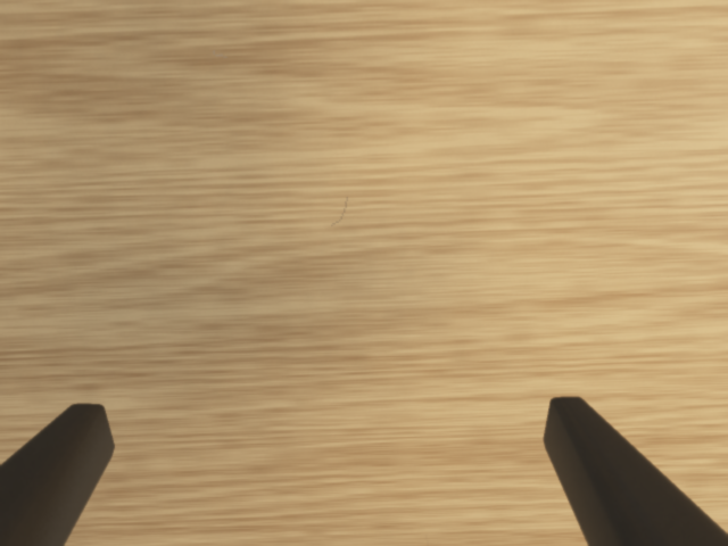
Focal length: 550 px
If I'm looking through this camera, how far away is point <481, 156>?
218 millimeters.
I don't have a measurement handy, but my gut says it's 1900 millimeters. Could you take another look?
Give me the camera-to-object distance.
218 millimeters.
